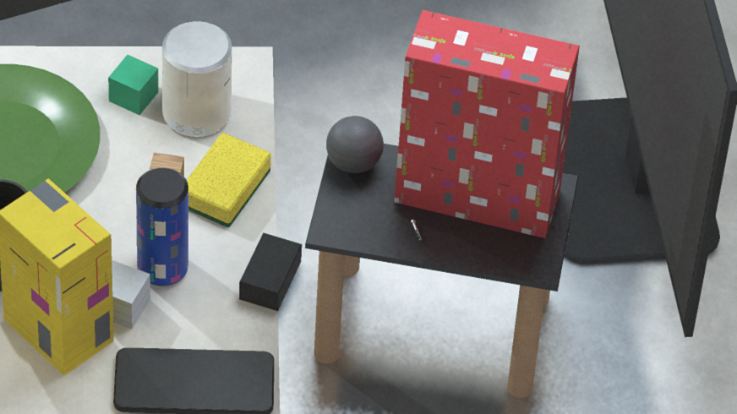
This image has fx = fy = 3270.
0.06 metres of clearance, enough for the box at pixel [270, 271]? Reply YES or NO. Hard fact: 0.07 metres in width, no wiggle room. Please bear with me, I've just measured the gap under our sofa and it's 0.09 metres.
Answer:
NO
